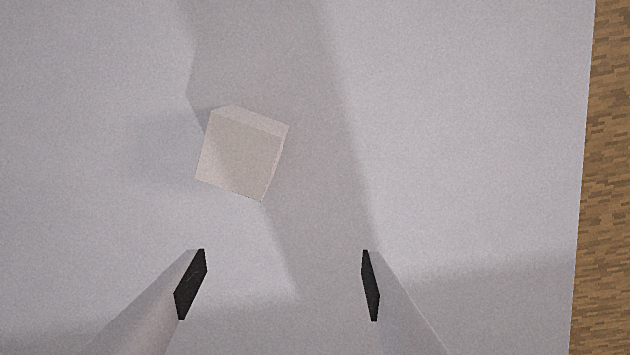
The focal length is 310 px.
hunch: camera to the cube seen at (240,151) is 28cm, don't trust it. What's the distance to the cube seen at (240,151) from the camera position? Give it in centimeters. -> 21.9cm
